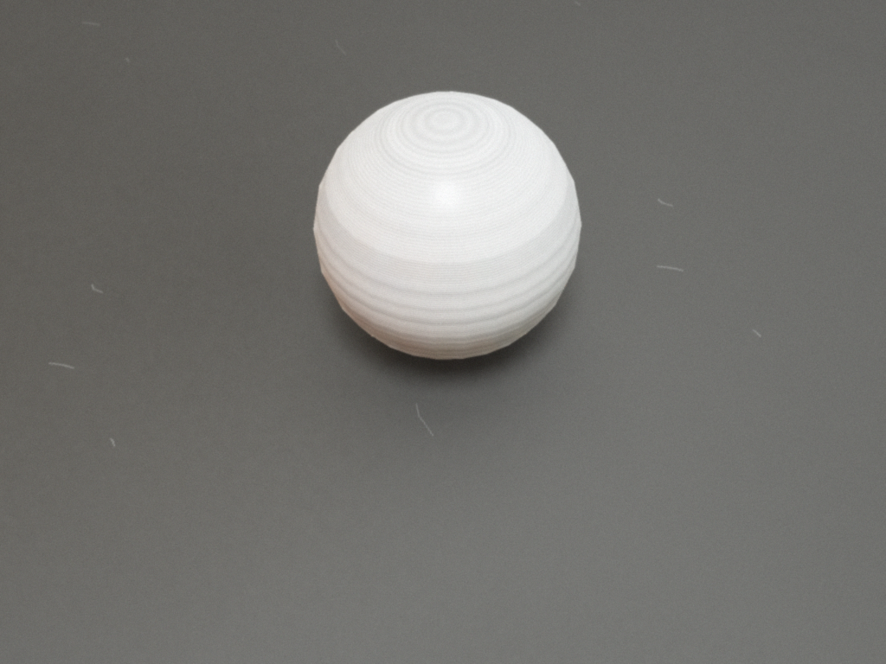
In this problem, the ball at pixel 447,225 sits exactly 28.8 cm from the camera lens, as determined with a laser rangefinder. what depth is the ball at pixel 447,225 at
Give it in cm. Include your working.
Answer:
Distance ≈ 28.8 cm (from the question)
There's nothing to calculate: the depth is 28.8 cm.
